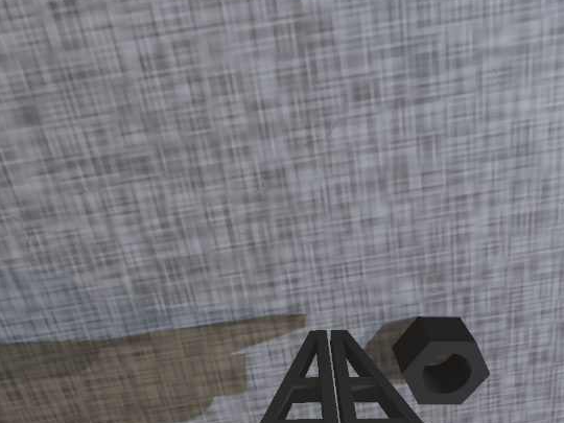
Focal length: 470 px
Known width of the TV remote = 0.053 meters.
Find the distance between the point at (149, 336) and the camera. 0.12 meters.
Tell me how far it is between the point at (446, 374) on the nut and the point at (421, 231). 0.041 meters.
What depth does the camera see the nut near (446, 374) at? 0.123 meters.
